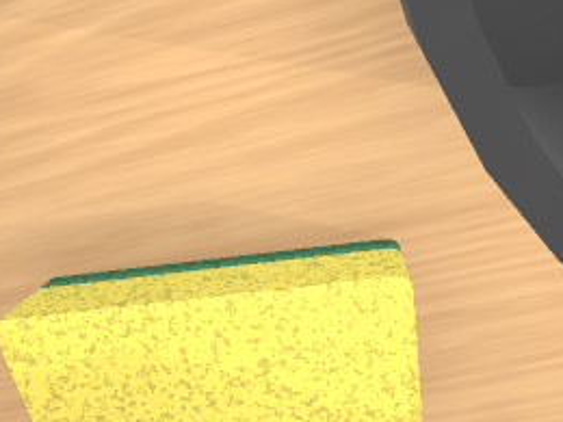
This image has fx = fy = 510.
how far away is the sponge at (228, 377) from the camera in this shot 11.4 cm.
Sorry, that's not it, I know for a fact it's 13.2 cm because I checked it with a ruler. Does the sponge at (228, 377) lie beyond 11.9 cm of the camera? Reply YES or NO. YES.
